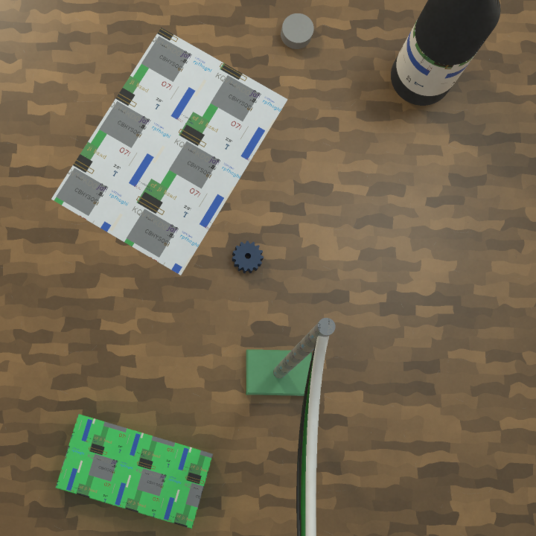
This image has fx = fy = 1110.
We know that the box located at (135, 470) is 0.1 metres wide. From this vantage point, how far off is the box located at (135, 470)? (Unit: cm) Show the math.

Physical span = 10.0 cm (your figure)
Opposite edges: (123, 508), (145, 434)
Apparent span = √((145 - 123)² + (508 - 434)²) = 77 px
Distance from the camera = focal length · physical span / apparent span = 1110 · 10.0 / 77 = 144.2 cm
